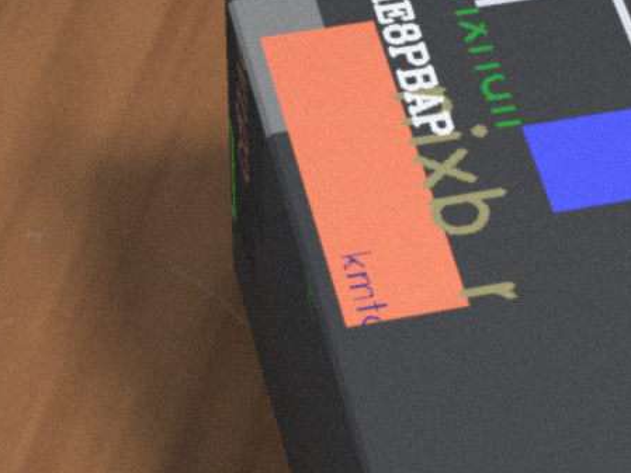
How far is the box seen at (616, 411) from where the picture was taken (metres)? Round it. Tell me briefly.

The camera is 0.33 m from the box seen at (616, 411).

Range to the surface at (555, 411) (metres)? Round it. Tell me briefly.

I'd say 0.33 m.

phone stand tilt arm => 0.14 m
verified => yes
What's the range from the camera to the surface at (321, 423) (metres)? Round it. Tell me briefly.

About 0.36 m from the camera.

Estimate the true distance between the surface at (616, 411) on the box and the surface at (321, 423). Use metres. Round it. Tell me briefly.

~0.05 m

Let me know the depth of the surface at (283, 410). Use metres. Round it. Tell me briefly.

Estimated at 0.4 m.

